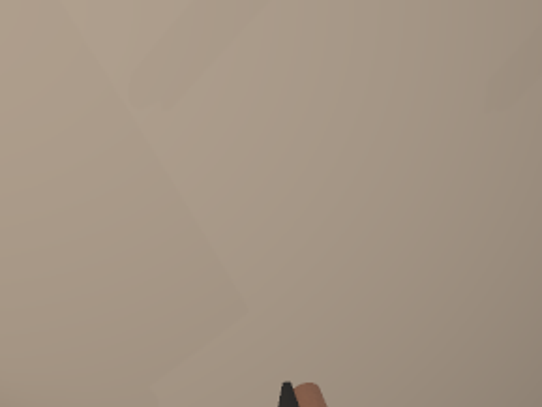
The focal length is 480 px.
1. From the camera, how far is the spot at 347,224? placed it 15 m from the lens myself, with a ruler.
I think there's been a mix-up: it looks like 15.1 centimetres, not 15 m.
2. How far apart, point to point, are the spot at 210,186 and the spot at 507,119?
10.3 centimetres
